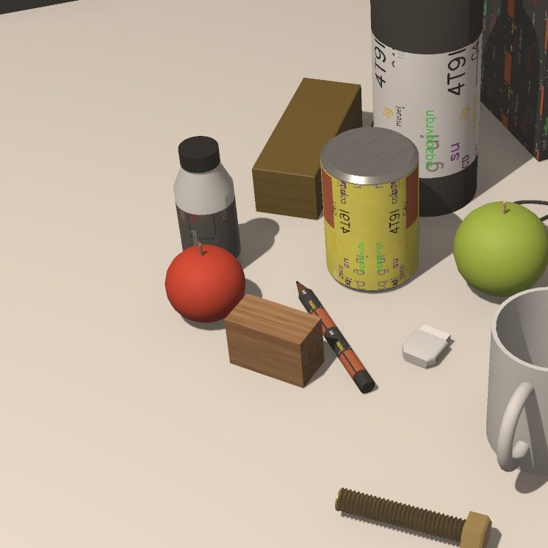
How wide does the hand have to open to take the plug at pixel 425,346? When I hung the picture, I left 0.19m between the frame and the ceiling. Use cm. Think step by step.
Distance from the camera ≈ 95.3 cm
Endpoints: (407, 339), (444, 353)
Size in pixels = √((444 - 407)² + (353 - 339)²) = 40 px
Focal length ≈ 1290 px
True size = distance from the camera × size in pixels / focal length = 95.3 × 40 / 1290 = 3.0 cm
